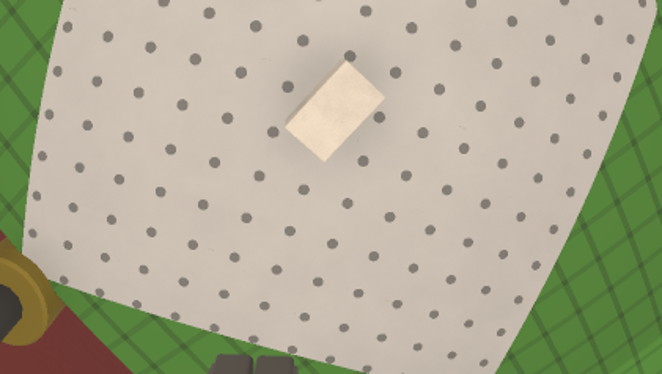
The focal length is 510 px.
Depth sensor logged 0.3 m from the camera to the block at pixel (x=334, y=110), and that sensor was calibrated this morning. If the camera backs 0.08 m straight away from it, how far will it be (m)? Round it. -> 0.38
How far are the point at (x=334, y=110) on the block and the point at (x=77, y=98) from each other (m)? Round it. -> 0.18
